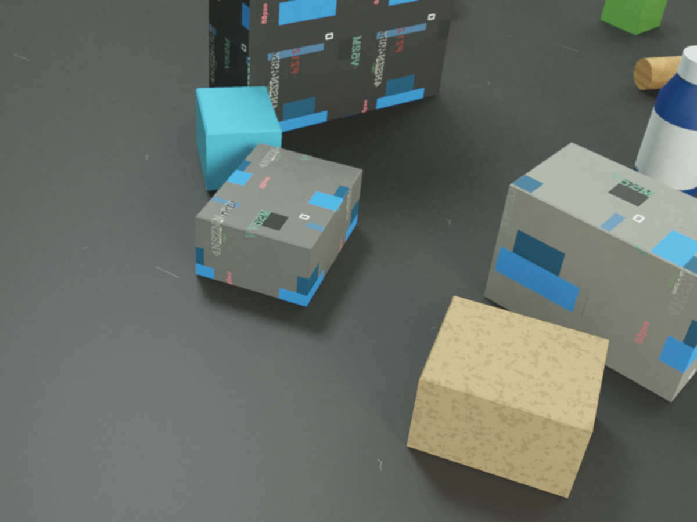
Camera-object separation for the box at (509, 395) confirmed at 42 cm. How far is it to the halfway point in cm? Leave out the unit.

21

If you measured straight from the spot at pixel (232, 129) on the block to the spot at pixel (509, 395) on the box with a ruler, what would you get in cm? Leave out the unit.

26.9

